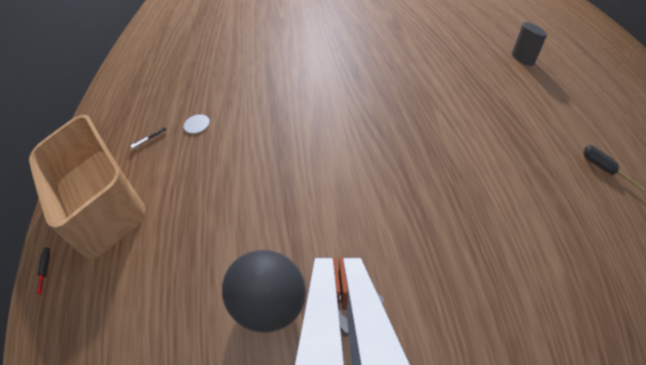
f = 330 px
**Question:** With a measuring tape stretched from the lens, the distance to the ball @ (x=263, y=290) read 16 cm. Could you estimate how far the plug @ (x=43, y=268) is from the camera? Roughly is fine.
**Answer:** 19 cm.

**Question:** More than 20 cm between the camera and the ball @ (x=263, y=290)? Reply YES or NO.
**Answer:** NO

